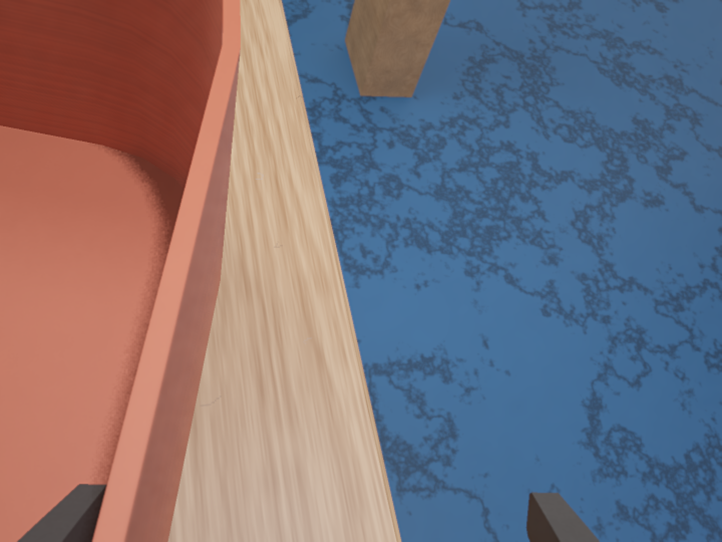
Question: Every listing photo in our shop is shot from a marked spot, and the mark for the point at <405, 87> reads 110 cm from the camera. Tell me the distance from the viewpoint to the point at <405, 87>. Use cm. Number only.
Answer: 110

